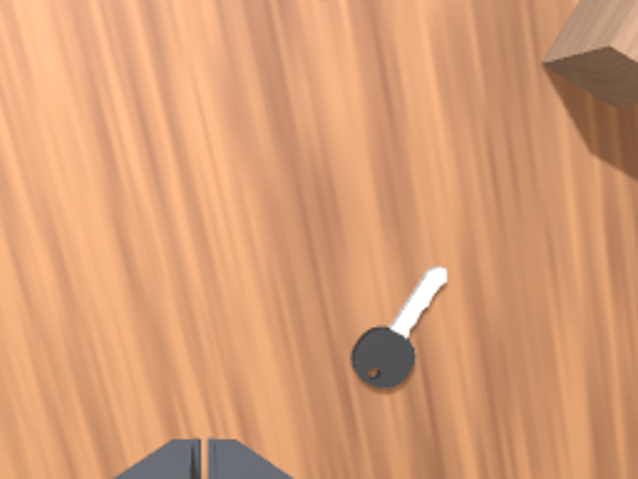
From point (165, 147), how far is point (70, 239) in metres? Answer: 0.039 metres
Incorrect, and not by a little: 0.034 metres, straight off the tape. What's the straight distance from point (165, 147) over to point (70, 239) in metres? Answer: 0.034 metres
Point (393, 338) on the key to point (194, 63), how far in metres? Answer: 0.087 metres
